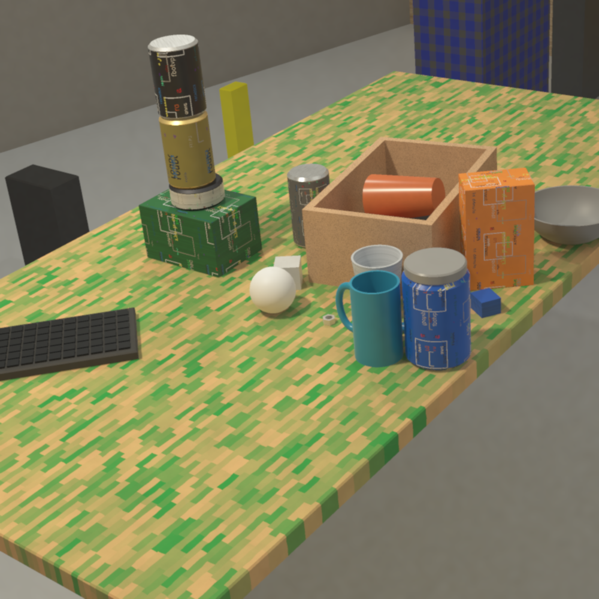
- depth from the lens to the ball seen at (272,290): 159 cm.
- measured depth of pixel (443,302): 140 cm.
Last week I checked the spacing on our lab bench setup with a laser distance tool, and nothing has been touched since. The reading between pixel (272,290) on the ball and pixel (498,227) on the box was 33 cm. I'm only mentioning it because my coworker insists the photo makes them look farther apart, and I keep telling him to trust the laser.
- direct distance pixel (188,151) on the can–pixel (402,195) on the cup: 33 cm.
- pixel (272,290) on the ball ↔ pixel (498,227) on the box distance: 33 cm.
